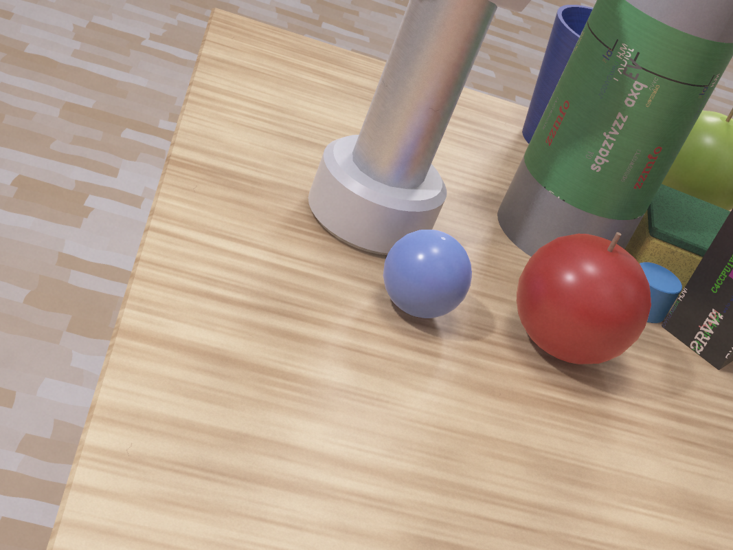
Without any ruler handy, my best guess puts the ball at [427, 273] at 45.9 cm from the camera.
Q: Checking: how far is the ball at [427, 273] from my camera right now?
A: 53 cm.
